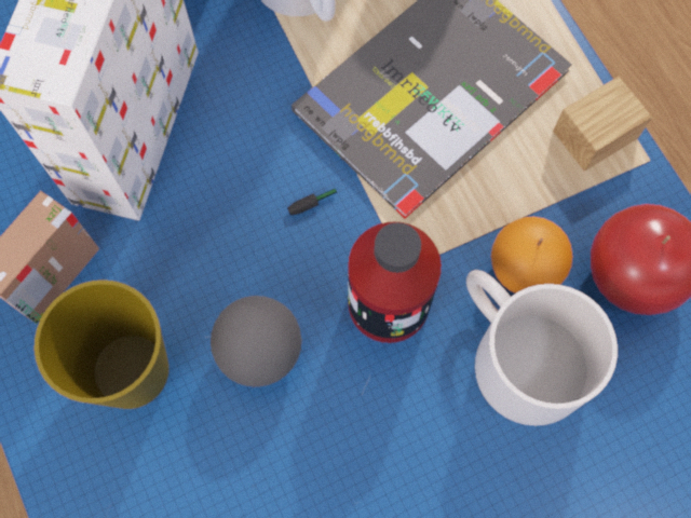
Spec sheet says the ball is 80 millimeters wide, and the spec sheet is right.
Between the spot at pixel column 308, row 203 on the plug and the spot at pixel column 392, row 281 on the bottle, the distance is 196 millimeters.
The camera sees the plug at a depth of 926 millimeters.
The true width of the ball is 80 millimeters.
